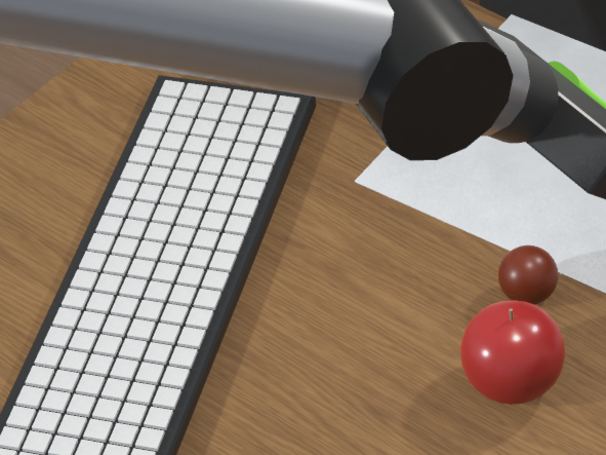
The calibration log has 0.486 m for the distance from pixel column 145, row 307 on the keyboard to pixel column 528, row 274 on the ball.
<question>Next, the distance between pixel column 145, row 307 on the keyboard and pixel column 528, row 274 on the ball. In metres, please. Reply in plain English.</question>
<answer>Straight-line distance, pixel column 145, row 307 on the keyboard to pixel column 528, row 274 on the ball: 0.486 m.</answer>
